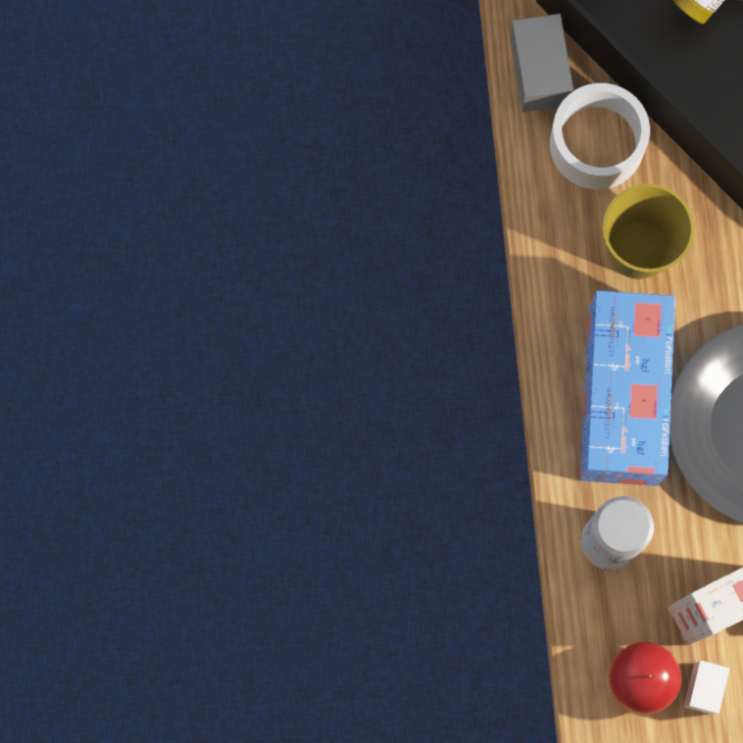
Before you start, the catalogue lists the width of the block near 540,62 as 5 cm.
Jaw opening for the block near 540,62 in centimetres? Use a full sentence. Width-wise, the block near 540,62 comes in at 5 cm.
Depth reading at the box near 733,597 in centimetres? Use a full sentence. The camera is separated from the box near 733,597 by 172 cm.
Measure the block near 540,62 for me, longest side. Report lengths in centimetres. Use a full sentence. Along its longest axis, the block near 540,62 measures 9 cm.
